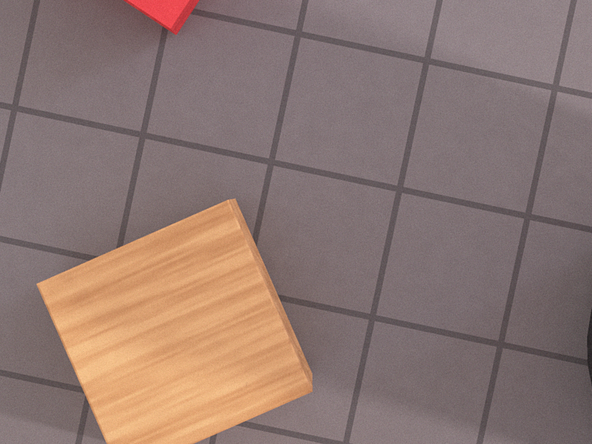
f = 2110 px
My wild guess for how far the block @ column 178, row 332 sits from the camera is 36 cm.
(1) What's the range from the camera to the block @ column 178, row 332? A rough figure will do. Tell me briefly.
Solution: The camera is separated from the block @ column 178, row 332 by 47 cm.
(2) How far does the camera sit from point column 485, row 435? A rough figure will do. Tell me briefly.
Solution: The distance between the lens and point column 485, row 435 is 51 cm.
